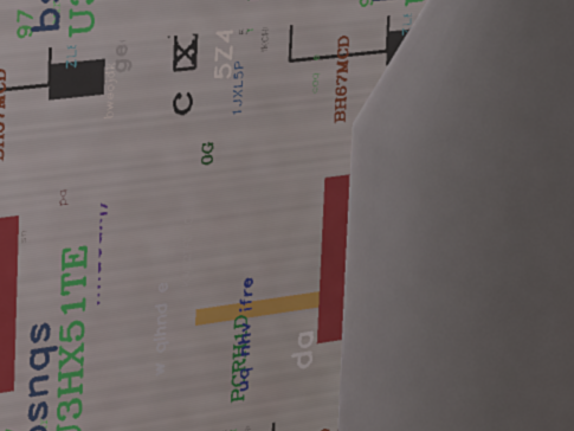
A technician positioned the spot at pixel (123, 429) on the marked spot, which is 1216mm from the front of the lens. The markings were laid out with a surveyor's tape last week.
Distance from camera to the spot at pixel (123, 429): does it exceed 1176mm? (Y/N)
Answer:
Y
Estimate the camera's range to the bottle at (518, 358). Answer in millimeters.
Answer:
999mm
